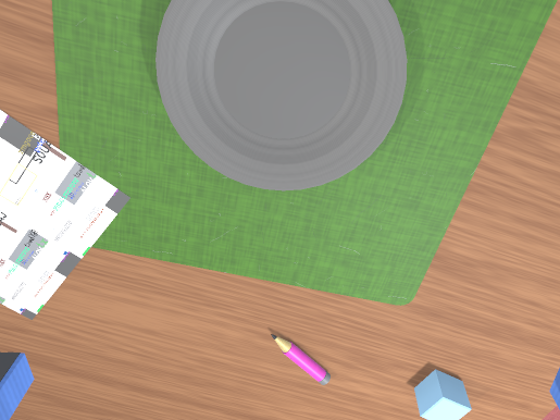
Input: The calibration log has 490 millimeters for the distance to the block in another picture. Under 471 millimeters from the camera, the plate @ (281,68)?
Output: yes
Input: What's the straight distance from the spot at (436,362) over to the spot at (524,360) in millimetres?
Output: 97 millimeters
